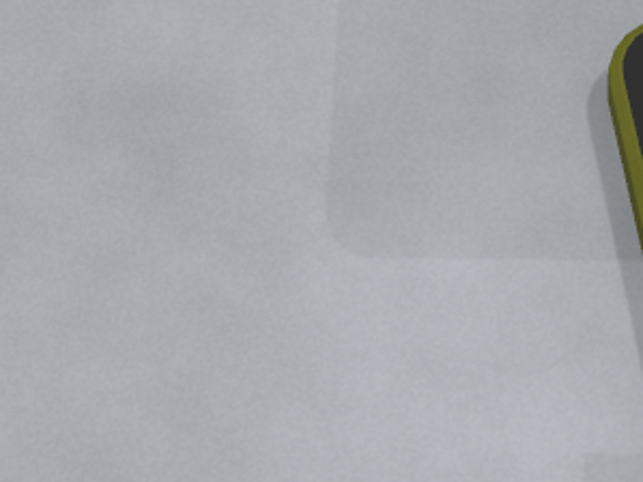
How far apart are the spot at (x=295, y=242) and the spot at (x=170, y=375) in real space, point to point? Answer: 2.8 cm
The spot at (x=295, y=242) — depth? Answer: Close to 19.2 cm.
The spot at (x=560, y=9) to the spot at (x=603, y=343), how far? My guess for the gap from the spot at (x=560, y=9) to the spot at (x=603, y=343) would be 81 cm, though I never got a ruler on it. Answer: 5.9 cm
